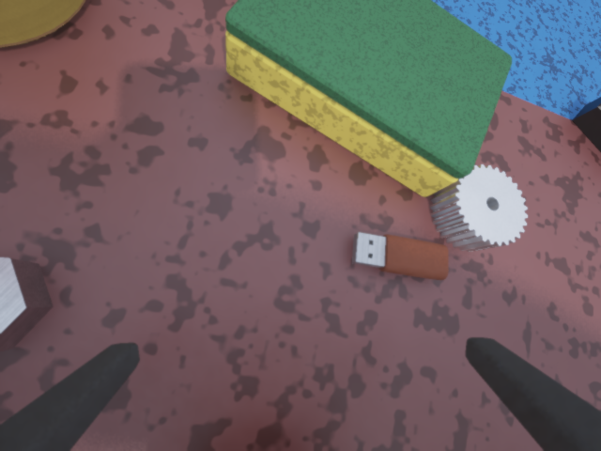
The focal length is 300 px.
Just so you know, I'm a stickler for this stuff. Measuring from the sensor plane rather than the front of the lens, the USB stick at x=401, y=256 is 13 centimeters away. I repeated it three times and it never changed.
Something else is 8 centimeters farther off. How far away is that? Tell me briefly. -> That would be 21 centimeters.
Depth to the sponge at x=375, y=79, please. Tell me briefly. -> The distance from the camera to the sponge at x=375, y=79 is 12.2 centimeters.
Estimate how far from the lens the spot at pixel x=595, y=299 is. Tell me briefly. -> The camera is separated from the spot at pixel x=595, y=299 by 16.1 centimeters.
